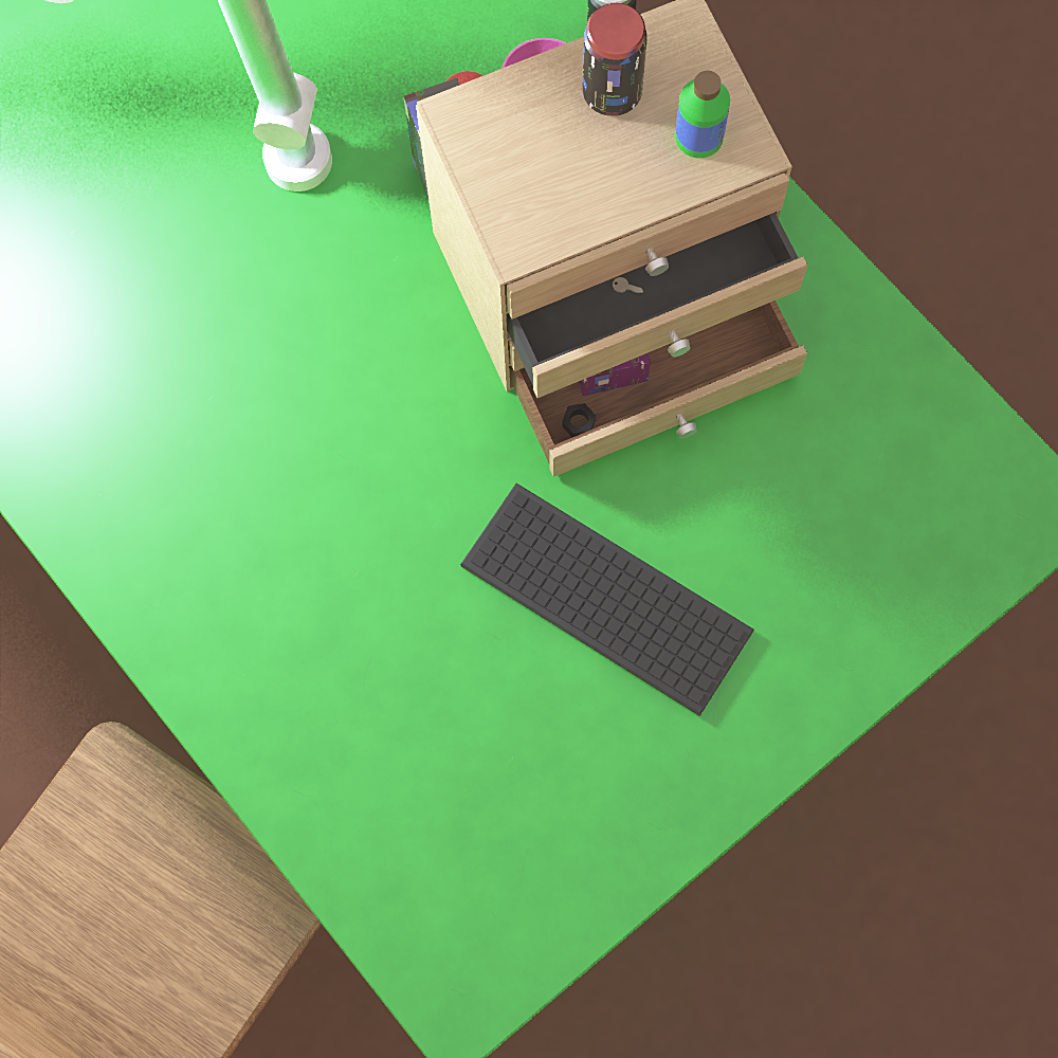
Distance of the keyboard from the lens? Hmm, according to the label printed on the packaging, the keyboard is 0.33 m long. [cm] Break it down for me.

True span ≈ 33.0 cm, as given
Edges: (488, 523), (726, 672)
Span in the image = √((726 - 488)² + (672 - 523)²) = 281 px
Focal length ≈ 1900 px
Distance = focal length · true span / span in the image = 1900 · 33.0 / 281 = 223.1 cm
